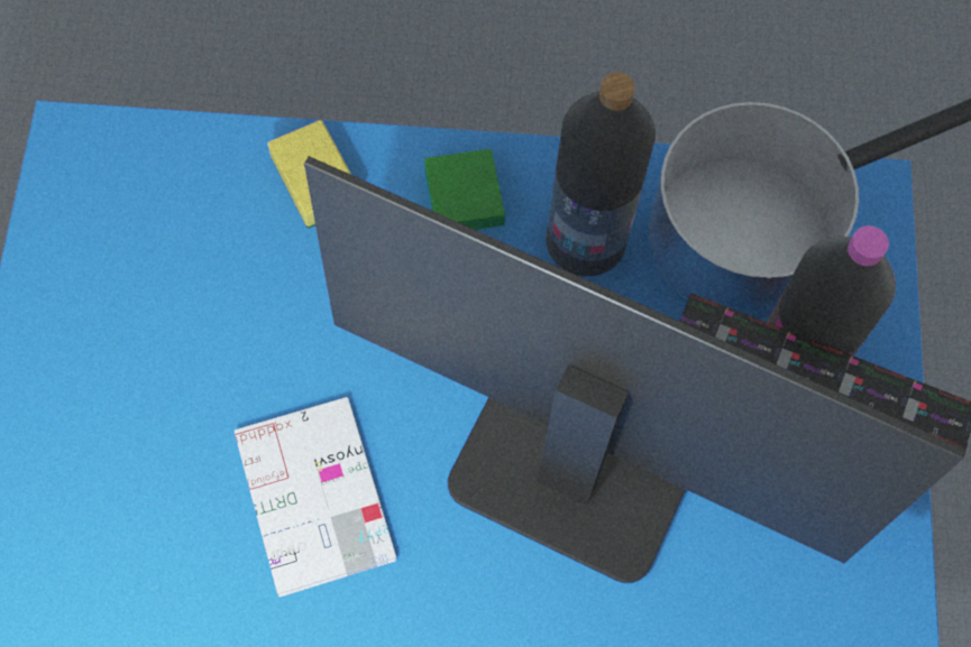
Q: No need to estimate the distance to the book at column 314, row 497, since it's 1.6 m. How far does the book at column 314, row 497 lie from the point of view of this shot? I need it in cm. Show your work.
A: Depth = 160.0 cm (your figure)
So the depth is 160.0 cm.
